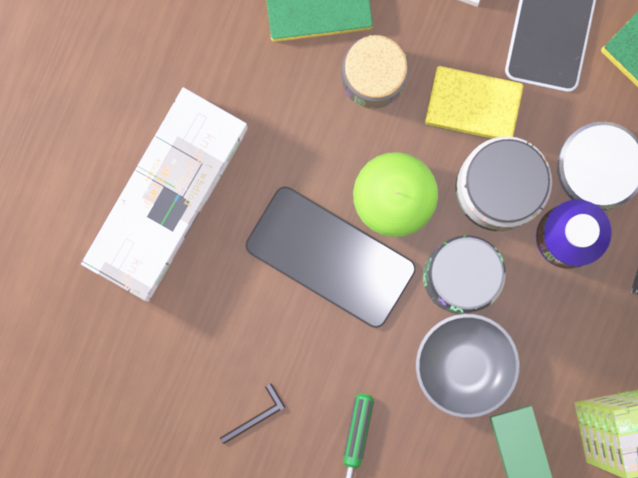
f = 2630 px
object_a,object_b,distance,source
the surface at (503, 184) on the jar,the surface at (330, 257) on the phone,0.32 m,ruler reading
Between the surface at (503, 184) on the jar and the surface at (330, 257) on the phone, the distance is 0.32 m.
